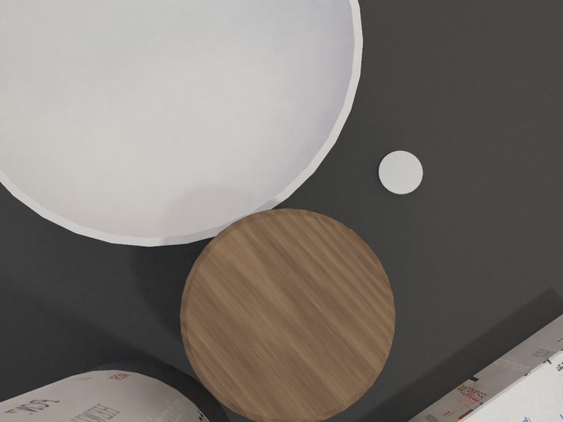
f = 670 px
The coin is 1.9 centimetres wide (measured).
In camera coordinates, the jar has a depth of 18.3 centimetres.
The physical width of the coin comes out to 1.9 centimetres.
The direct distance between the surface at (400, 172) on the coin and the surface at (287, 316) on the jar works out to 12.3 centimetres.
